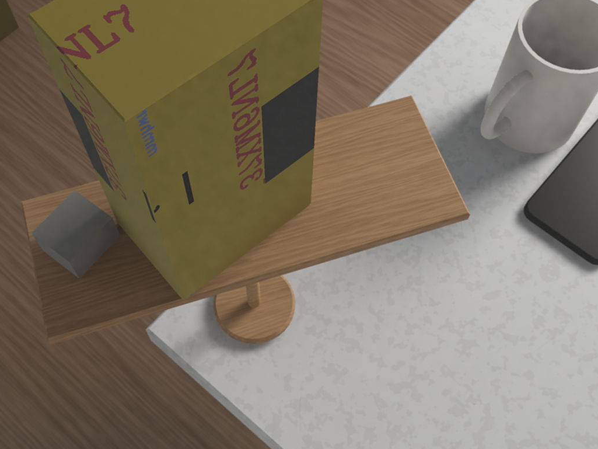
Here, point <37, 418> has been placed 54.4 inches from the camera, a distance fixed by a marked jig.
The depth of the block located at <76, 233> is 16.2 inches.
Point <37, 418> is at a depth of 54.4 inches.
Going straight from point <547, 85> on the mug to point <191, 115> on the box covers 14.6 inches.
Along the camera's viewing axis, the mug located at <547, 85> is 22.7 inches out.
